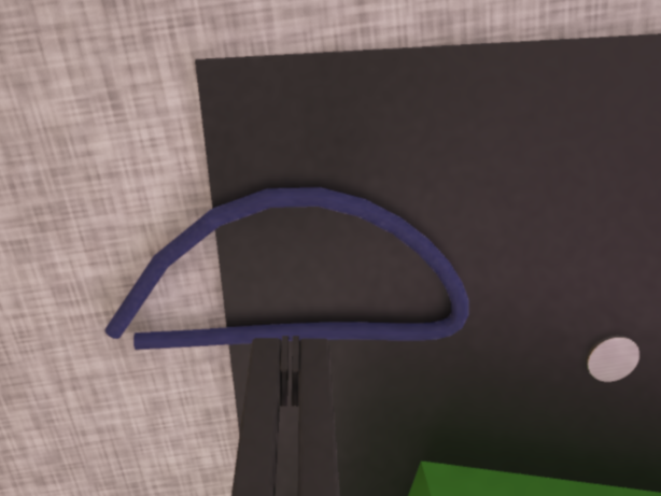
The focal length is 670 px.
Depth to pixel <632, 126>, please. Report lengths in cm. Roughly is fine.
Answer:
22 centimeters
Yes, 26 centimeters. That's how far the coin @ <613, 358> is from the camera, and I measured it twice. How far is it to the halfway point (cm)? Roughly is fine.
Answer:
13 centimeters
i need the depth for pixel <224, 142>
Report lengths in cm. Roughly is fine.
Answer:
21 centimeters
